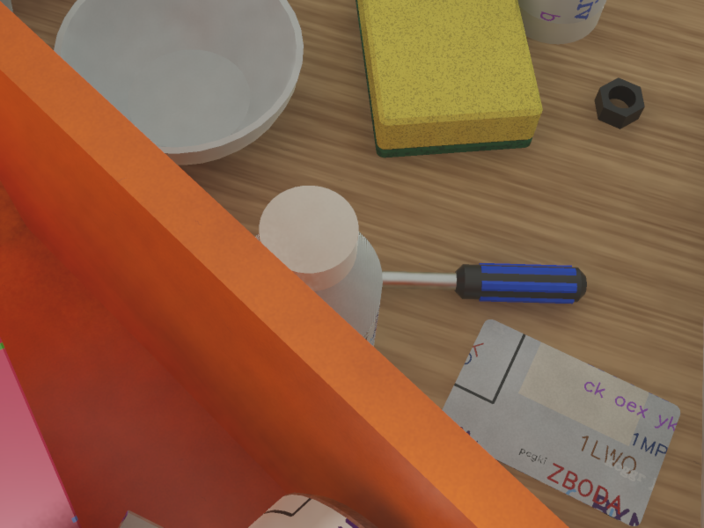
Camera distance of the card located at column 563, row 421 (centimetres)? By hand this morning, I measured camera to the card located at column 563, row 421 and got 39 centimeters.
39 centimeters
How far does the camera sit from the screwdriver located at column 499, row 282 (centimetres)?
~40.1 centimeters
